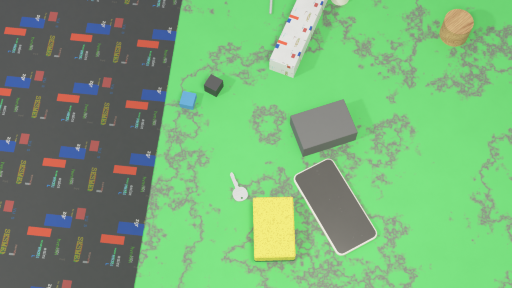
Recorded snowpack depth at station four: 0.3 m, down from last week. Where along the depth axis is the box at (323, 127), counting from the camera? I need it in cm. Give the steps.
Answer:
True span ≈ 9.8 cm
Opposite edges: (294, 136), (351, 118)
Apparent span = √((351 - 294)² + (136 - 118)²) = 60 px
Focal length ≈ 830 px
Distance from the camera = focal length · true span / apparent span = 830 · 9.8 / 60 = 135.6 cm
